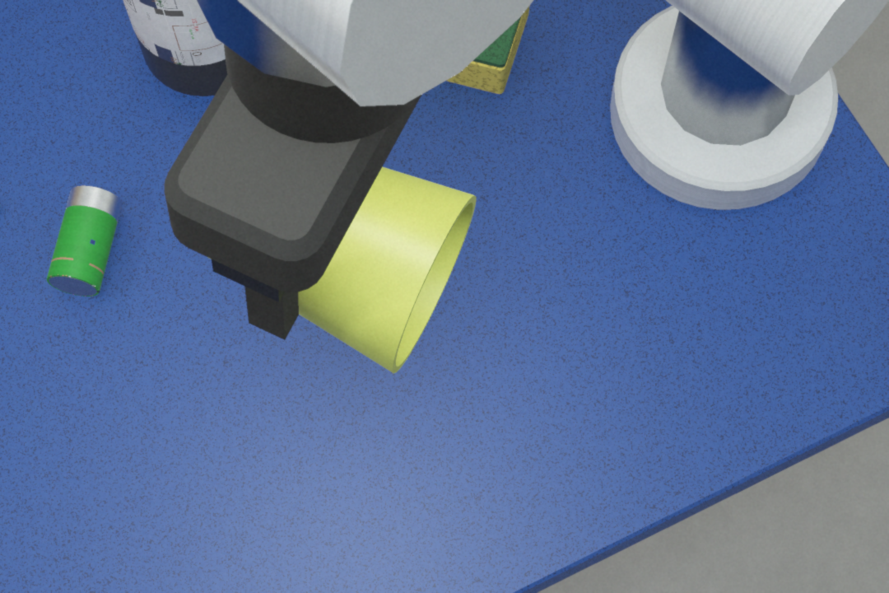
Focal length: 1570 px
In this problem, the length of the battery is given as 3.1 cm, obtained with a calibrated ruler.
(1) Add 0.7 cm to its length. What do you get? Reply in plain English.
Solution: That would be 3.8 cm.
